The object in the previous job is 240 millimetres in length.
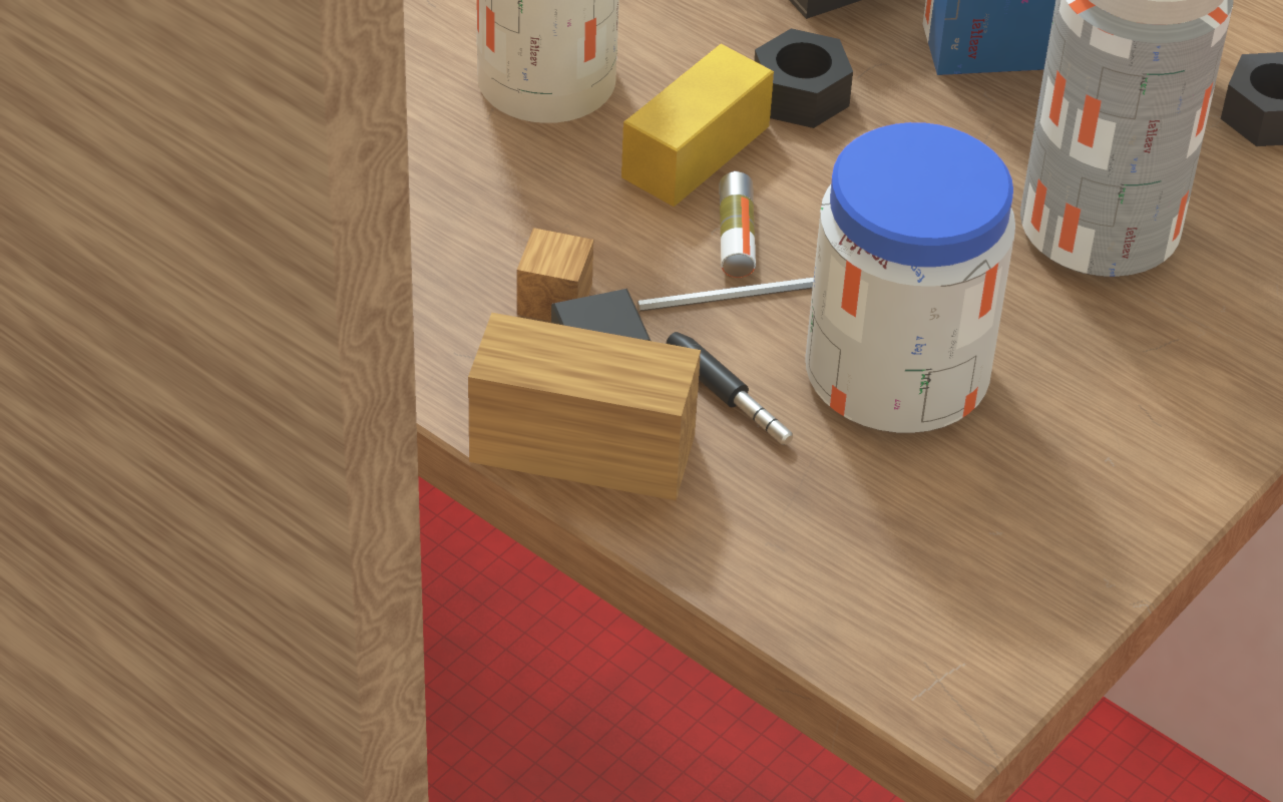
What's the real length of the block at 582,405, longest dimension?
About 88 millimetres.
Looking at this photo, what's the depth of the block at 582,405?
About 1129 millimetres from the camera.
